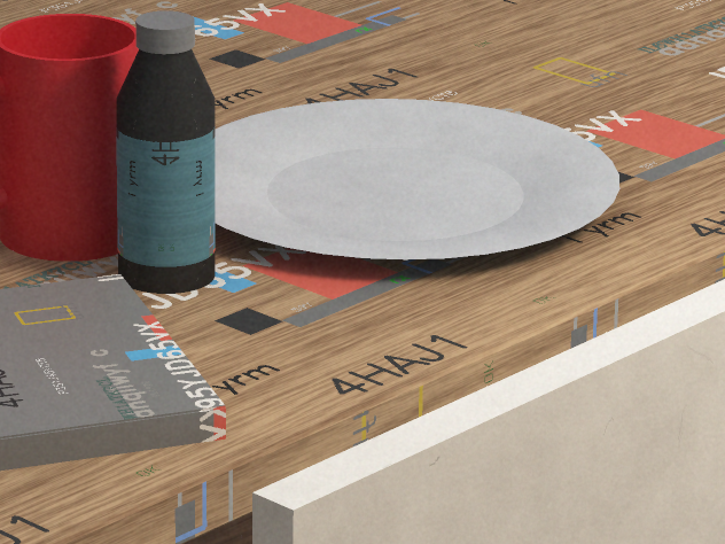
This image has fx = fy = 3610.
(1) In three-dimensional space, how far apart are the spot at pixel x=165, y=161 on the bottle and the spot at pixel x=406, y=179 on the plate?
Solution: 0.21 m.
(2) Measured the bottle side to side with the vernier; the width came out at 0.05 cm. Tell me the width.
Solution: That 0.05 cm doesn't fit this picture. I'd estimate 0.05 m.
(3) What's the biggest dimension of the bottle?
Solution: 0.15 m.
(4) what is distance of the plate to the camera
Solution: 1.99 m.
